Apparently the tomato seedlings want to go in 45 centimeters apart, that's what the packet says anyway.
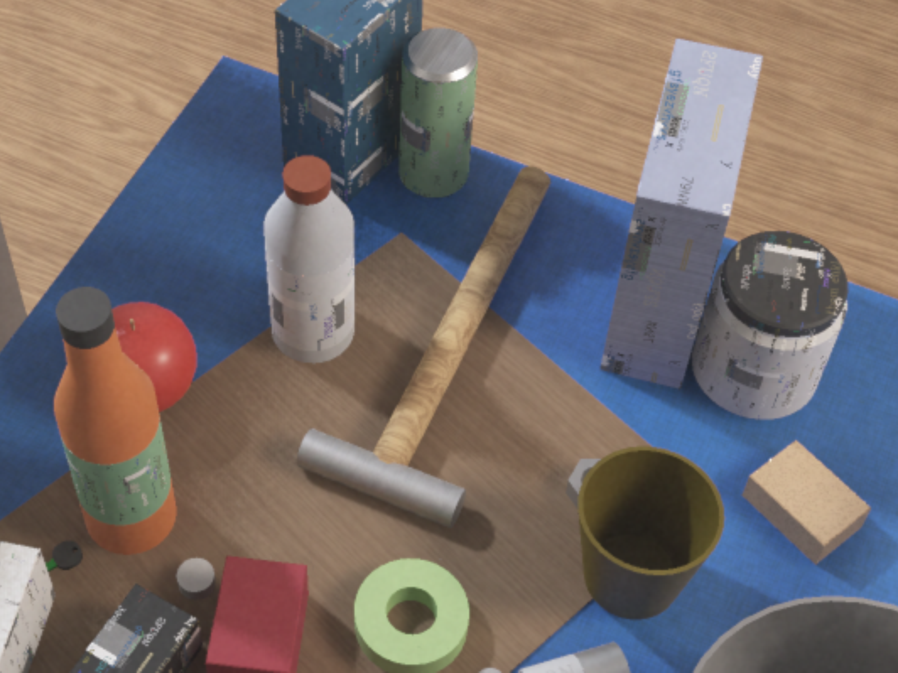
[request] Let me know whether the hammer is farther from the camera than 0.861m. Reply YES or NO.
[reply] YES
